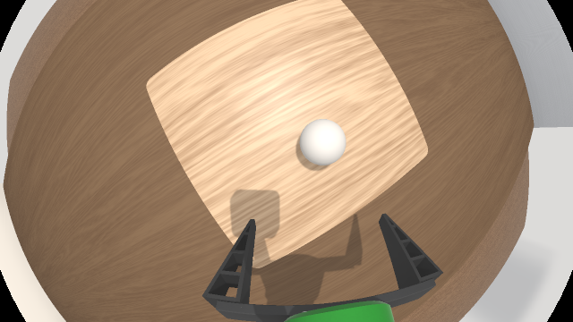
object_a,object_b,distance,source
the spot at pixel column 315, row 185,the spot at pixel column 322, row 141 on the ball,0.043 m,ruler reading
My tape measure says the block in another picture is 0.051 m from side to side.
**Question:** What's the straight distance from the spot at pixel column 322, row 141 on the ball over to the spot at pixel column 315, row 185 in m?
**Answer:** 0.043 m.

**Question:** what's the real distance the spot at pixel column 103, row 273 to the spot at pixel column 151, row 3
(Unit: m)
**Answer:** 0.309 m.

